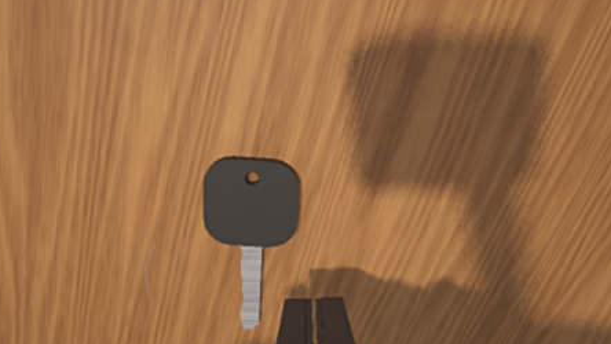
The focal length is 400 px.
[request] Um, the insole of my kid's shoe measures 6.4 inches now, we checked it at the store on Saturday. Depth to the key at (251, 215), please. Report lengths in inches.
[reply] 4.6 inches
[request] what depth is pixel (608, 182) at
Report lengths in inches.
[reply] 4.7 inches
